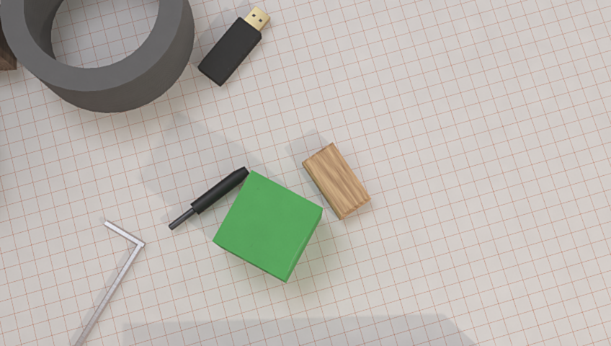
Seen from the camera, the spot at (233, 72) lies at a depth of 47.9 cm.
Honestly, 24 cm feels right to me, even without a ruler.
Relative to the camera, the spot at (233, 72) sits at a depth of 47.9 cm.
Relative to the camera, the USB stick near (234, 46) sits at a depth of 47.4 cm.
